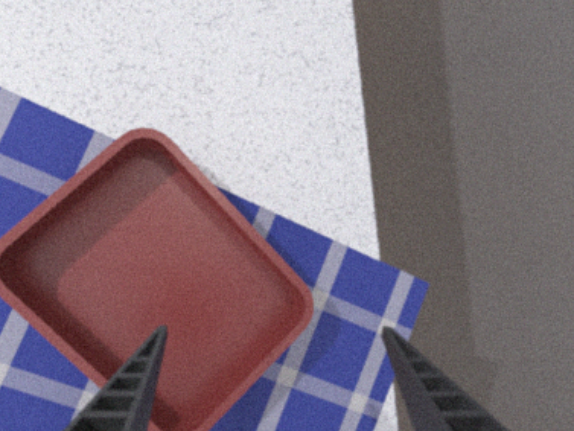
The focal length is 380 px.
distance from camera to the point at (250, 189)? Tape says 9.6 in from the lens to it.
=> 9.6 in.
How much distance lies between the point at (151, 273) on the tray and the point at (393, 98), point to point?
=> 27.6 in.
